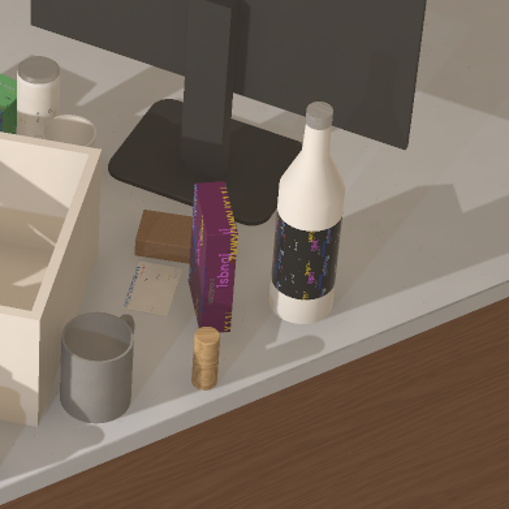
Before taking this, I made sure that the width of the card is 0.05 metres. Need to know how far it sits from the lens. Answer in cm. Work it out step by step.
Physical size = 5.0 cm (as stated)
Endpoints: (132, 282), (172, 295)
Size in the image = sqrt((172 - 132)^2 + (295 - 282)^2) = 42 px
Focal length: about 2960 px
Depth = focal length * physical size / size in the image = 2960 * 5.0 / 42 = 352.4 cm
